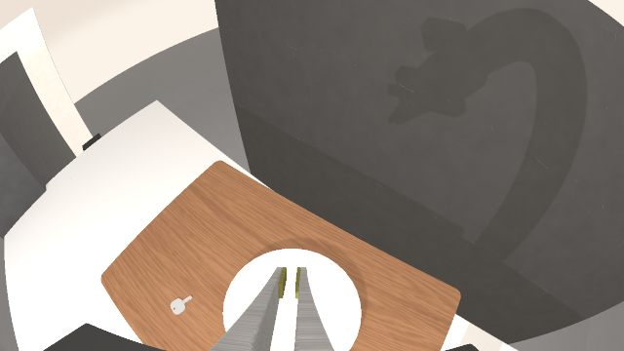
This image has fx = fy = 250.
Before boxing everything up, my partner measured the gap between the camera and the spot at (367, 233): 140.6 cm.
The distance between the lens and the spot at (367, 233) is 140.6 cm.
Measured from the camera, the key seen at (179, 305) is 48.1 cm away.
